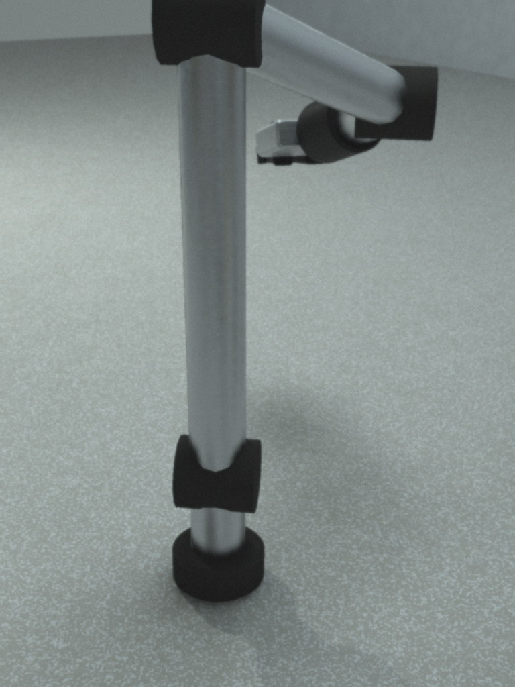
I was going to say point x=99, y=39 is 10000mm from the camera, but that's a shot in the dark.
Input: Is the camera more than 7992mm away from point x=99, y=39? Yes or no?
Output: No
